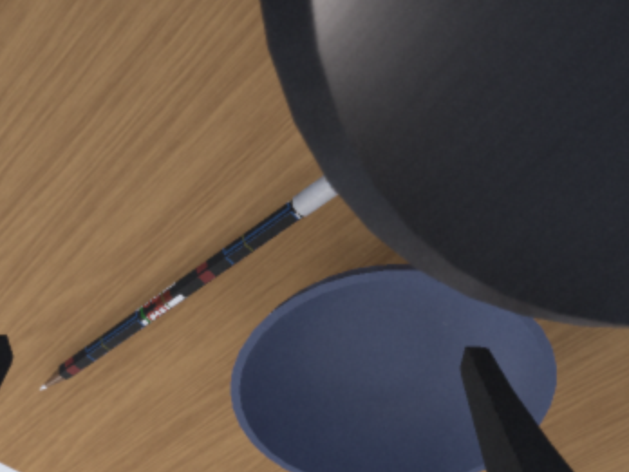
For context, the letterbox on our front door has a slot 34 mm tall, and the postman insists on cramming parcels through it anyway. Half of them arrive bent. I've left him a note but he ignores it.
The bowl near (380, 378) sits 211 mm from the camera.
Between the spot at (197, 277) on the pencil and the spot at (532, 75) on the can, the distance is 153 mm.
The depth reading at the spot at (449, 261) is 49 mm.
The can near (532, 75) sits 40 mm from the camera.
